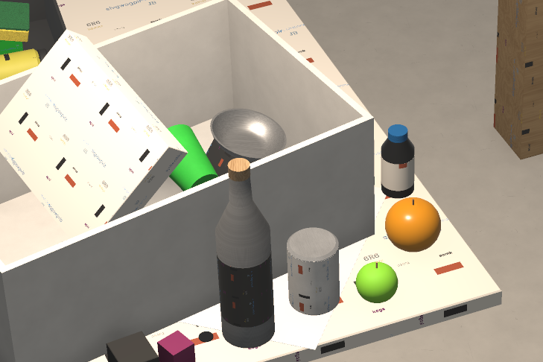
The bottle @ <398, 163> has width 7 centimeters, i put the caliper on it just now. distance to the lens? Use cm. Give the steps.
Physical size = 7.0 cm (your figure)
Opposite edges: (381, 161), (414, 161)
Size in pixels = 414 − 381 = 33 px
Focal length ≈ 2030 px
Distance from the camera = focal length × physical size ÷ size in pixels = 2030 × 7.0 ÷ 33 = 430.6 cm
